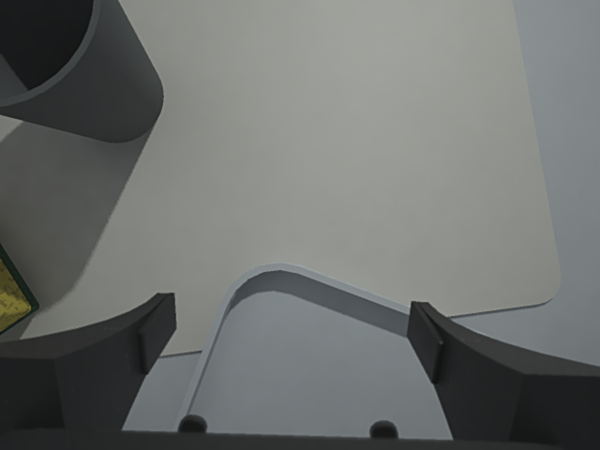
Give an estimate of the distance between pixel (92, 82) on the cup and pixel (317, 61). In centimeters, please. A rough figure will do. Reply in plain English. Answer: As the crow flies, pixel (92, 82) on the cup to pixel (317, 61) is 14 centimeters.
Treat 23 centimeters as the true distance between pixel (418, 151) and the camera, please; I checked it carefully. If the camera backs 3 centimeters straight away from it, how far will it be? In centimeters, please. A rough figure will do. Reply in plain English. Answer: That comes to 26 centimeters.
